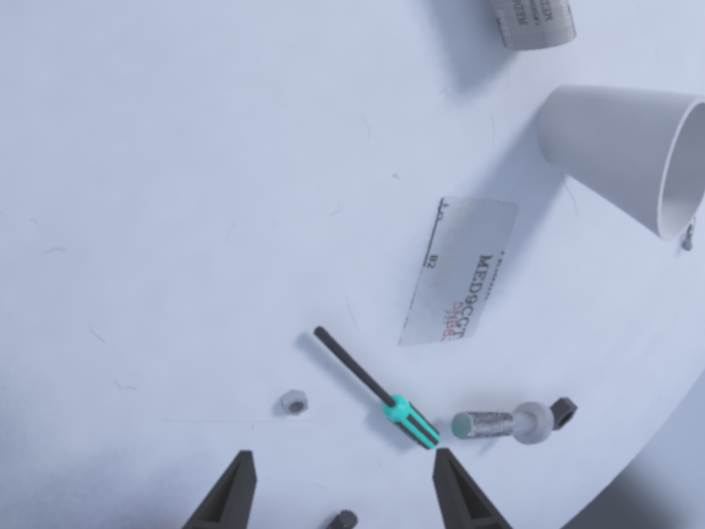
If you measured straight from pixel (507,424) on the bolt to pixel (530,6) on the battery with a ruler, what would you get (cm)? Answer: Approximately 26.6 cm.
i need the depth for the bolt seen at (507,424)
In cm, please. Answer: The bolt seen at (507,424) sits about 26.6 cm away.
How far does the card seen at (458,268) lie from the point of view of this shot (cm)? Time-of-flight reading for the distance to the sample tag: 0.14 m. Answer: Around 20.3 cm.
